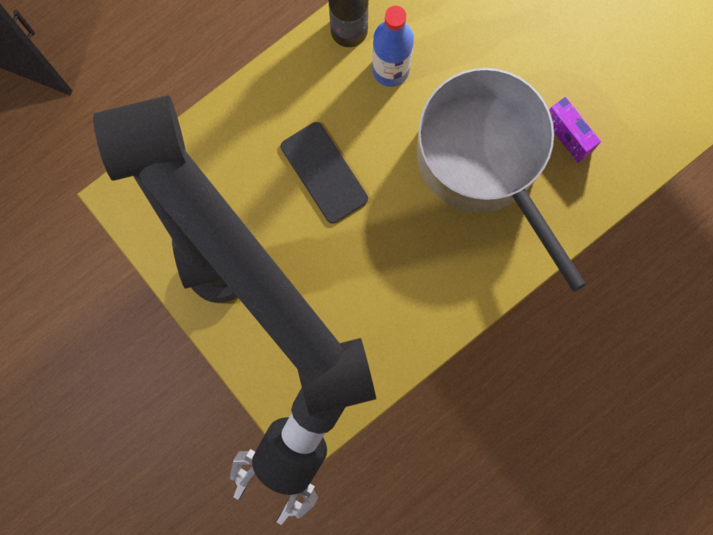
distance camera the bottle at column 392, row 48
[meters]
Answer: 1.64 m
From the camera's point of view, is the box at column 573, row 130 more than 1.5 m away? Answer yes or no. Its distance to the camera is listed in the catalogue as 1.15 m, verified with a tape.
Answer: no
